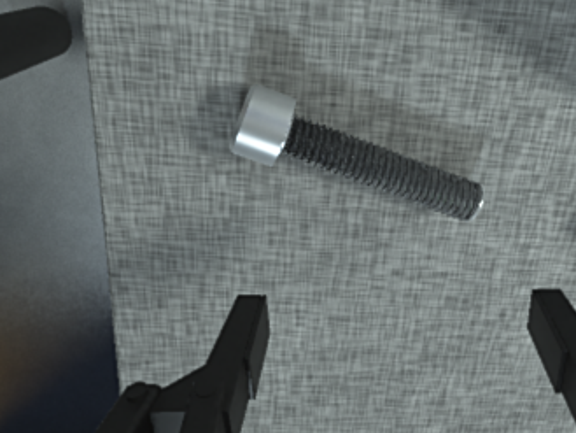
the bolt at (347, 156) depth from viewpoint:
22 cm
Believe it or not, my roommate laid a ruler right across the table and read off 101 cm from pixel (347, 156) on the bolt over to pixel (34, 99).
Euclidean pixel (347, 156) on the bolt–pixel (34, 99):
101 cm
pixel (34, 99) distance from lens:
108 cm
